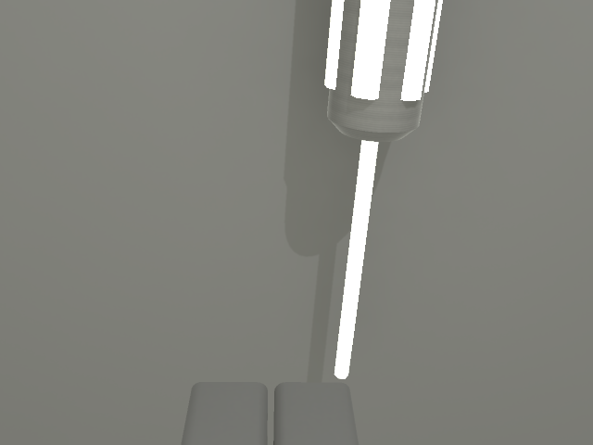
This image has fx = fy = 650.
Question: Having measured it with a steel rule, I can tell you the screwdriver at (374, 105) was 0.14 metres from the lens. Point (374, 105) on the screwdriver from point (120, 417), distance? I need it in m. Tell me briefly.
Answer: As the crow flies, point (374, 105) on the screwdriver to point (120, 417) is 0.128 metres.

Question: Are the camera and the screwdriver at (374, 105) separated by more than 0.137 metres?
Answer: Yep

